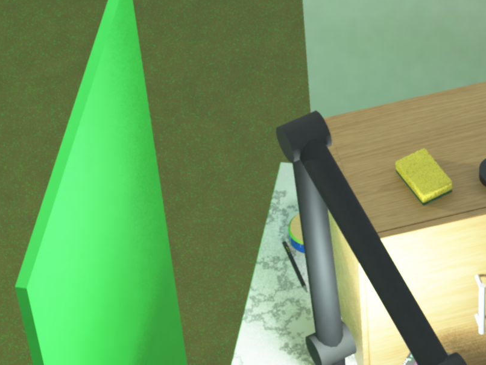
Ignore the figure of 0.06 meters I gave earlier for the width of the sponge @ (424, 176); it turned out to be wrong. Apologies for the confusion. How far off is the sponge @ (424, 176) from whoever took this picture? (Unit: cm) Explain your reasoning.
Real size ≈ 6.4 cm
Edge pixels: (409, 188), (438, 165)
Size in pixels = sqrt((438 - 409)^2 + (188 - 165)^2) = 37 px
Focal length ≈ 2380 px
Depth = focal length * real size / size in pixels = 2380 * 6.4 / 37 = 411.7 cm
